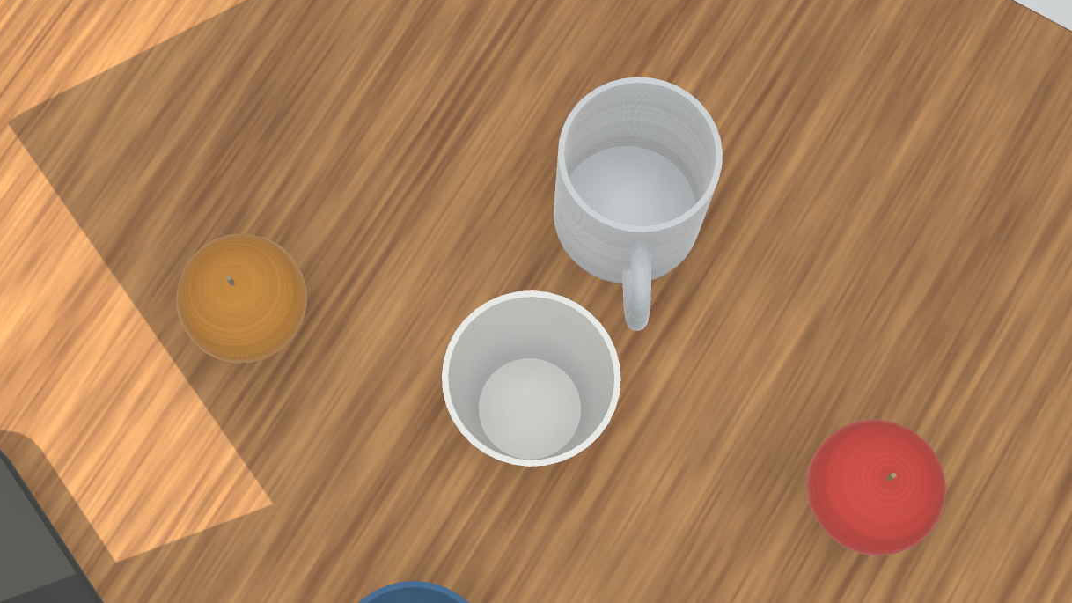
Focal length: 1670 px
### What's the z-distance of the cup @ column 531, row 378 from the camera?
approx. 87 cm

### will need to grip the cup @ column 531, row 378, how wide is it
approx. 8.4 cm

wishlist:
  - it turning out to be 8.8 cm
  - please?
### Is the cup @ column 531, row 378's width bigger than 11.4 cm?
nope

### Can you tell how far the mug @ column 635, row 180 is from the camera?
approx. 89.7 cm

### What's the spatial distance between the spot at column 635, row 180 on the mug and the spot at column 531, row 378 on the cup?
approx. 12.2 cm

